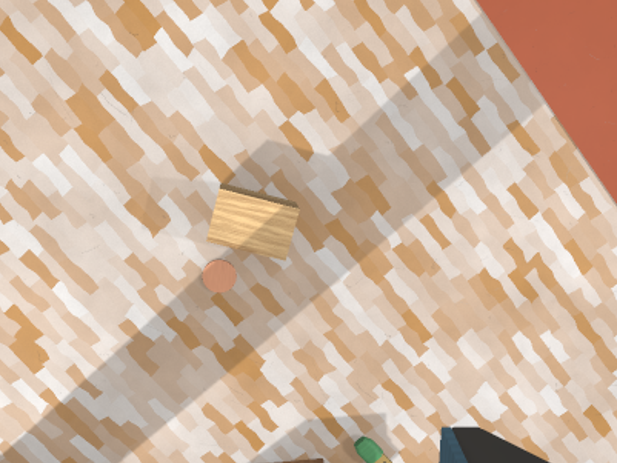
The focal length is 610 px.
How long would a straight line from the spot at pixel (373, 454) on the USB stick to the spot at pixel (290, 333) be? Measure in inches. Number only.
4.1

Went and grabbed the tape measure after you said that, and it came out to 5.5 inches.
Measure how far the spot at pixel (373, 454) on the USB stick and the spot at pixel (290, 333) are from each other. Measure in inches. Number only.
5.5

